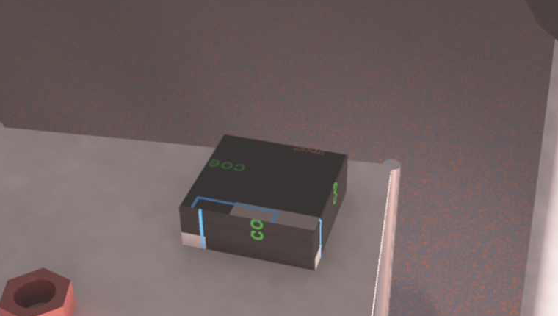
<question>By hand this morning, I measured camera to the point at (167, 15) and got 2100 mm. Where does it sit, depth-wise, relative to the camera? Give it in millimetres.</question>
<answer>2100 mm</answer>
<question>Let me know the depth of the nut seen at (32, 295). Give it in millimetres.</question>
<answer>450 mm</answer>
